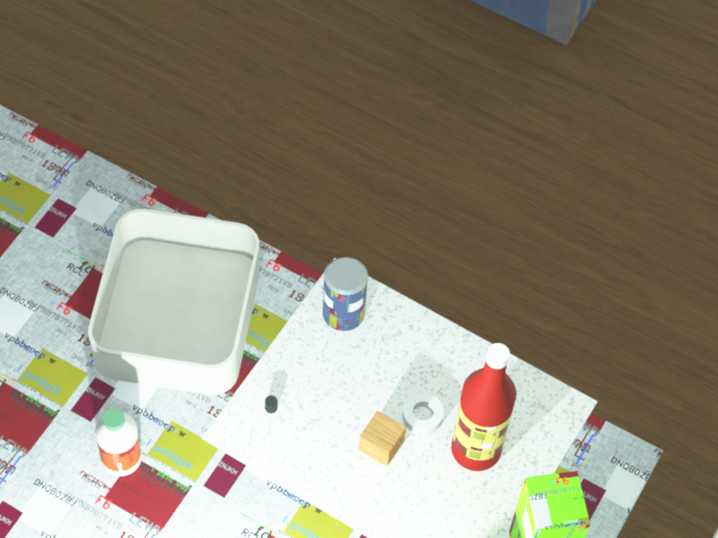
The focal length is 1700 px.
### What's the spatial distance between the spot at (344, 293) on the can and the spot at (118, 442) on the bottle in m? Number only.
0.4

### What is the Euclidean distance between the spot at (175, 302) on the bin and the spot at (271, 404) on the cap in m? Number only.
0.24

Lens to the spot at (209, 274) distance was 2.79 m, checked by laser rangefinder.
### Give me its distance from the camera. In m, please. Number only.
2.79

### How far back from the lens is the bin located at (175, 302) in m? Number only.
2.76

